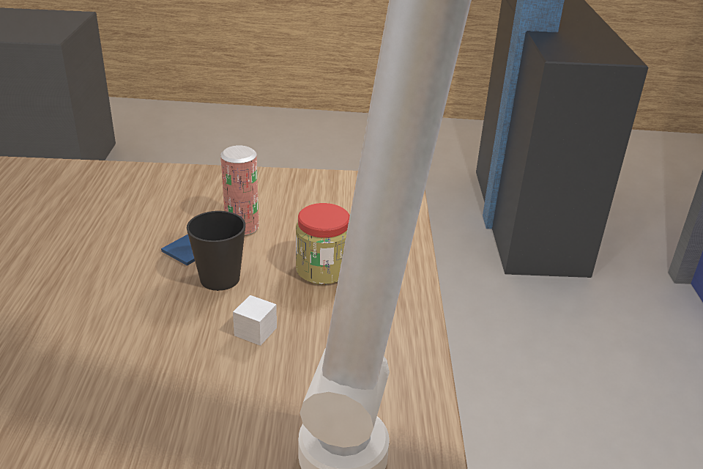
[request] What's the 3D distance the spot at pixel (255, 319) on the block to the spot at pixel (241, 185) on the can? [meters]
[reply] 0.256 m
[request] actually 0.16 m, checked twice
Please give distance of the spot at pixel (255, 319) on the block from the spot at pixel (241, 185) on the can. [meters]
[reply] 0.16 m
